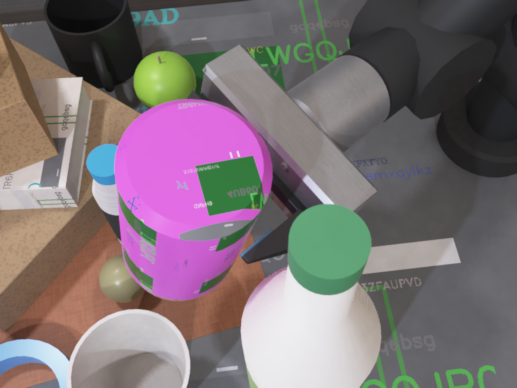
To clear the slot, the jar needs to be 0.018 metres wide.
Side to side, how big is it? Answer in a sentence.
The physical width of the jar comes out to 0.078 metres.

